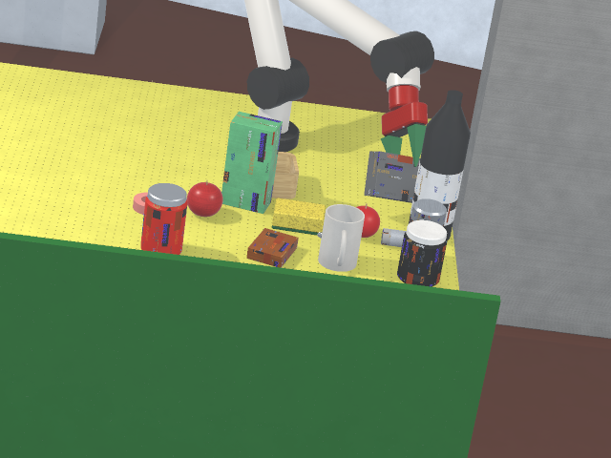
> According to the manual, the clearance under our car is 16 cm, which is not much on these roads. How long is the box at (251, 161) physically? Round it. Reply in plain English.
Along its longest axis, the box at (251, 161) measures 19 cm.
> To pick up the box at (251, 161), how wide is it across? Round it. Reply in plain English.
Measured across, the box at (251, 161) comes to 10 cm.
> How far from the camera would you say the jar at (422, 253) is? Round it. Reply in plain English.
The range from the camera to the jar at (422, 253) is 344 cm.
